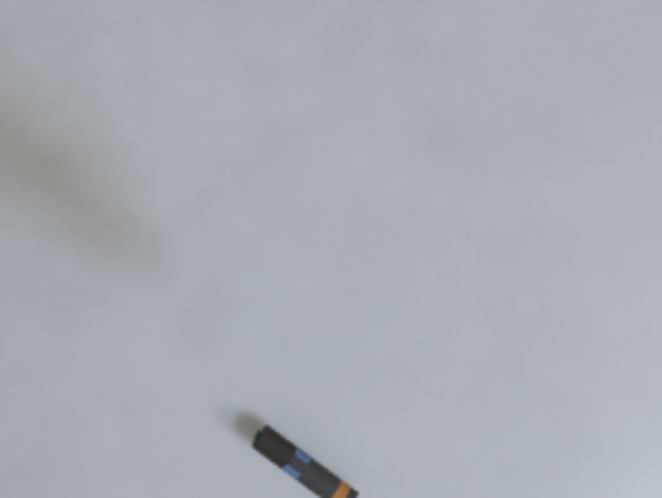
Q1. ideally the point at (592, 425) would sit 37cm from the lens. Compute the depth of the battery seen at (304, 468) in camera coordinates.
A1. 26.7cm.

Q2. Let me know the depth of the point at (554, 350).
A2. 27.9cm.

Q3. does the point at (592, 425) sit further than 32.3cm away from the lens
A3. No.

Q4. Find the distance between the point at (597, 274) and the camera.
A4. 27.9cm.

